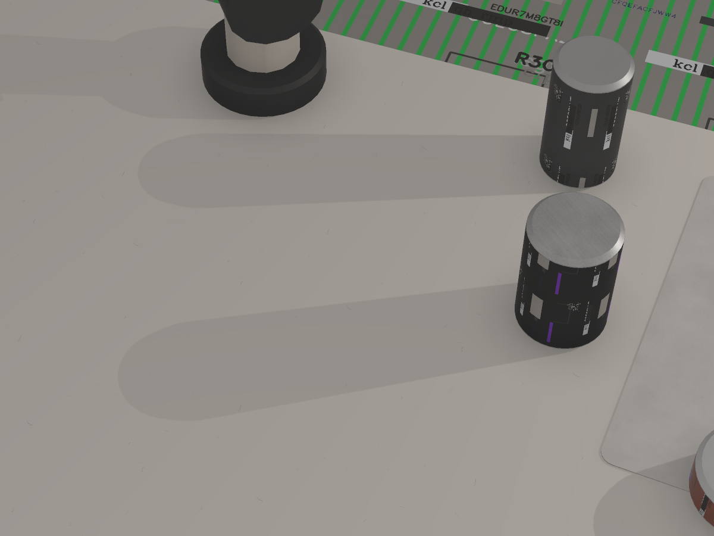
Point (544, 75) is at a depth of 235.6 cm.
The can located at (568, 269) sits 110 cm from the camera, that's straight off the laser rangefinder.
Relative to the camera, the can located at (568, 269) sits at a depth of 110 cm.
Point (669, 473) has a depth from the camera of 110.8 cm.
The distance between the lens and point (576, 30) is 230.8 cm.
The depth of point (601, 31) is 230.7 cm.
